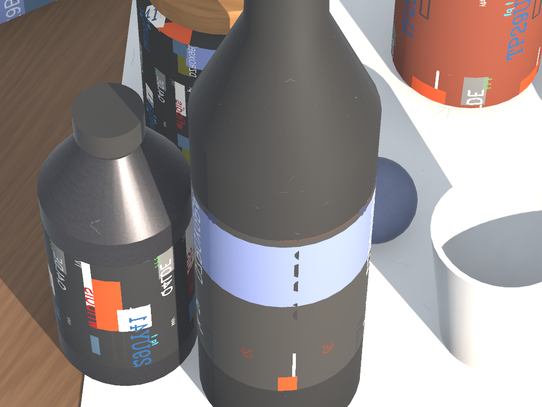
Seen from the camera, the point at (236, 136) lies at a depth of 70.1 centimeters.
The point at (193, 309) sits 86 centimeters from the camera.
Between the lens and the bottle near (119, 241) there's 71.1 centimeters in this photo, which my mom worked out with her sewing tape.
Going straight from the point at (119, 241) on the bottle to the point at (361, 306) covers 10 centimeters.
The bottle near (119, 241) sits 71.1 centimeters from the camera.
